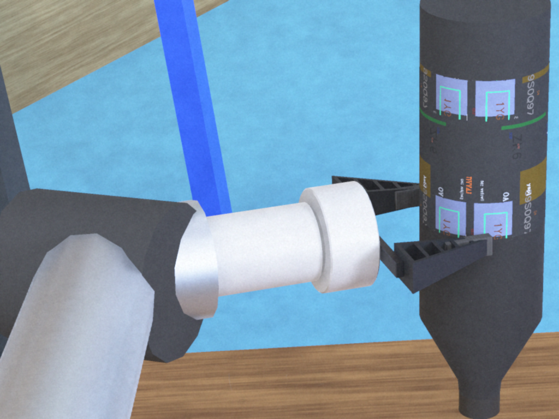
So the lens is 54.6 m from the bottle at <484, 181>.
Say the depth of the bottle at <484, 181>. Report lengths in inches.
Roughly 54.6 inches. The 54.6 m figure must have the wrong number or unit.
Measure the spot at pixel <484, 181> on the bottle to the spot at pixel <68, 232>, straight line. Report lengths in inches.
11.1 inches
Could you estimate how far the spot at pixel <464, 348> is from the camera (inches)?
56.9 inches
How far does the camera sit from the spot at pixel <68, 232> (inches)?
52.4 inches
